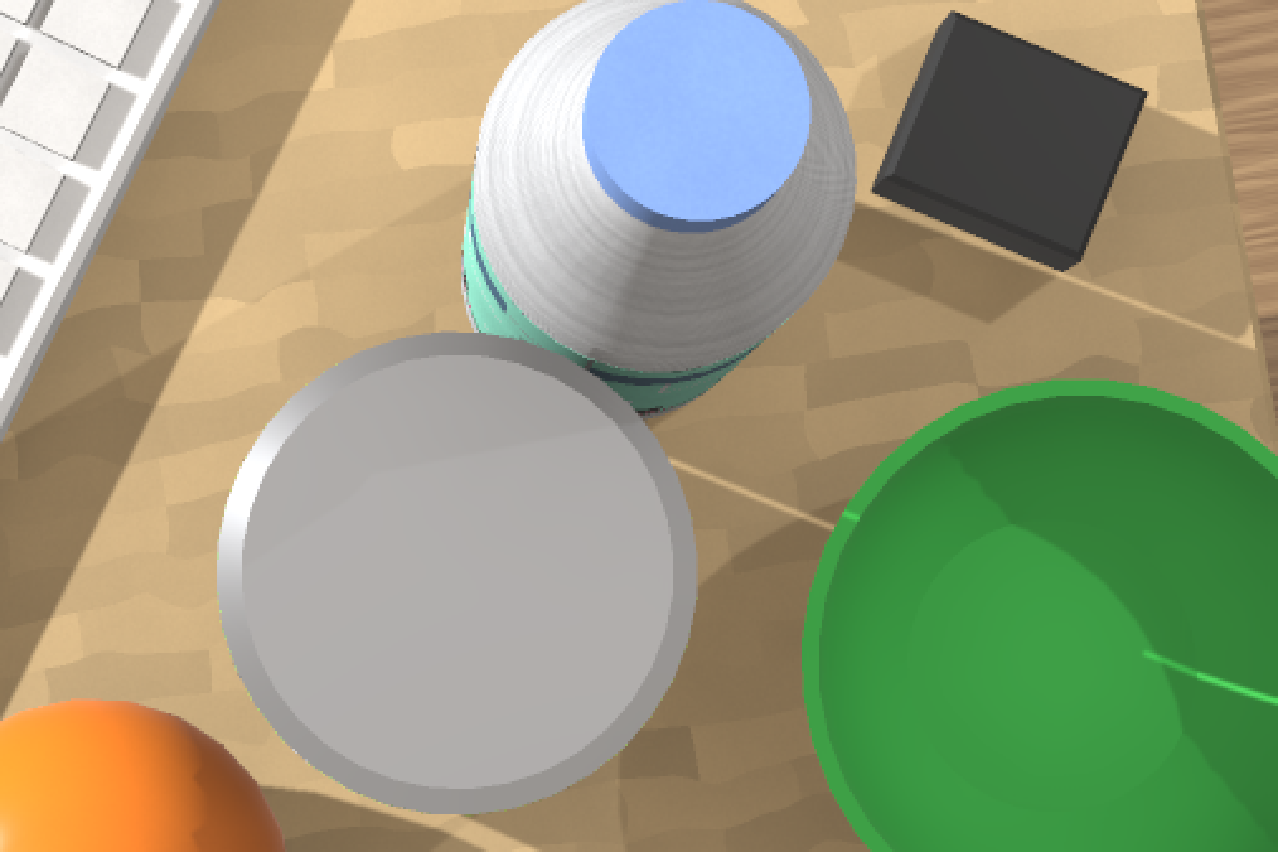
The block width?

About 4 centimetres.

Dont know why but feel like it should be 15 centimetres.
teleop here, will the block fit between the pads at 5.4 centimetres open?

Yep.

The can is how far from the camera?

About 49.7 centimetres.

